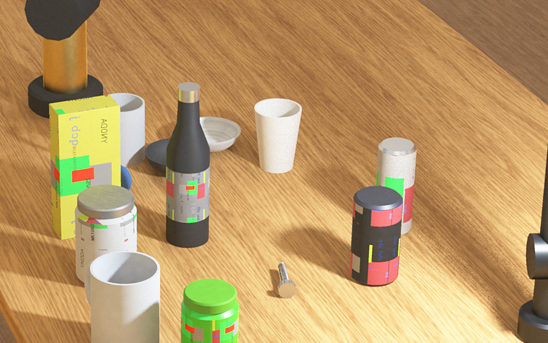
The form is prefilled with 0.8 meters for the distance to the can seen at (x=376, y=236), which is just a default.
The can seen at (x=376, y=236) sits 2.5 meters from the camera.
